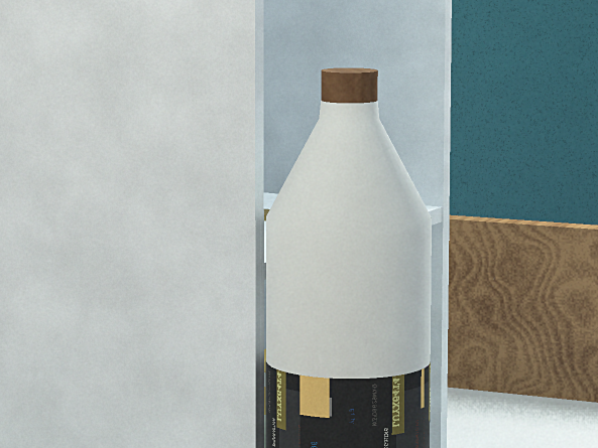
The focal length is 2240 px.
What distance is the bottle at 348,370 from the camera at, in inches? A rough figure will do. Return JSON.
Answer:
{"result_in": 46}
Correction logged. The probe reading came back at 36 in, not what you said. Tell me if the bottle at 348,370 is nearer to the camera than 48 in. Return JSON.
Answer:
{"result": true}
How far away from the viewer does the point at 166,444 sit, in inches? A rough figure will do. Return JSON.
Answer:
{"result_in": 39}
